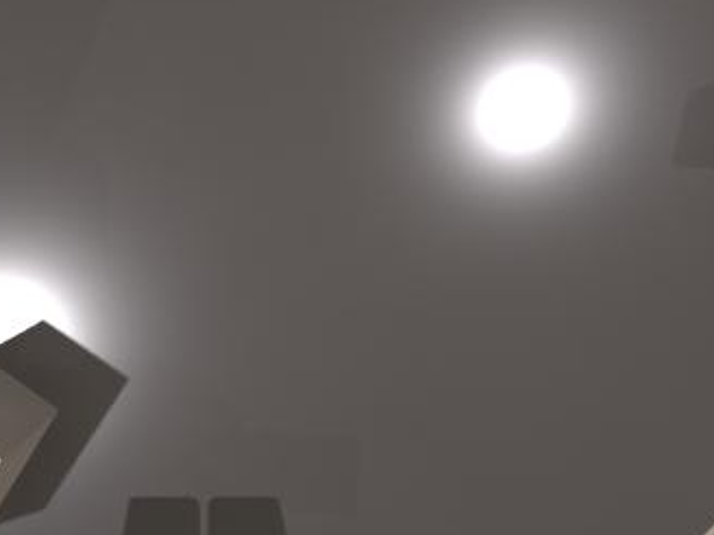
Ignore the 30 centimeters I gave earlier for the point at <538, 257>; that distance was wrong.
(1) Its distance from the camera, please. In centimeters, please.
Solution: 22.4
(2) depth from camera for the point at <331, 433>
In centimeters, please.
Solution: 23.3
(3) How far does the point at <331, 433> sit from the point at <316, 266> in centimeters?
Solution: 5.9
